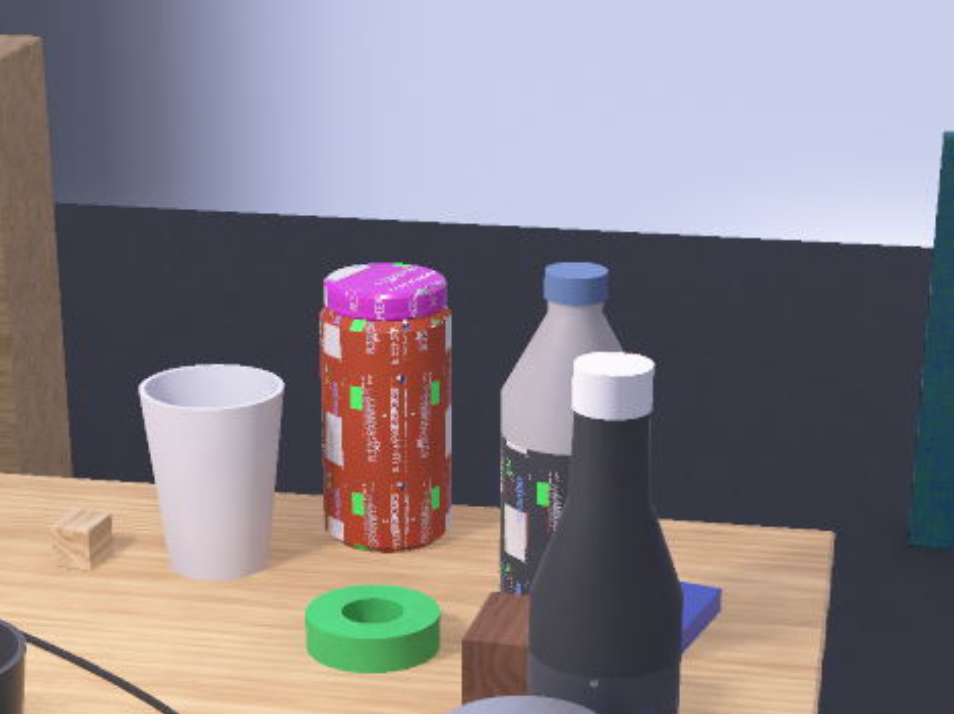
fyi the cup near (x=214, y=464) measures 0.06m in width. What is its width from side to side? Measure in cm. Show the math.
True size = 6.0 cm, as given
There's nothing to calculate: the width is 6.0 cm.
